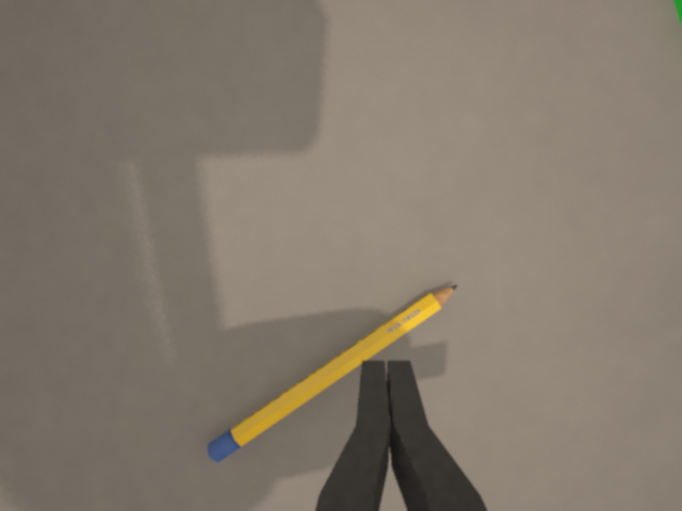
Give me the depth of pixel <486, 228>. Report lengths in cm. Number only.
16.4

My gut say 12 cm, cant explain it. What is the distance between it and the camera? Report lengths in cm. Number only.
16.4

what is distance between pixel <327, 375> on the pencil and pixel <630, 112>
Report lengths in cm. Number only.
14.4

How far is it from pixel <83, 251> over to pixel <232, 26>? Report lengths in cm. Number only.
7.3

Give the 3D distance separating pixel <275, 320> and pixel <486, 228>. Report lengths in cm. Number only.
8.2

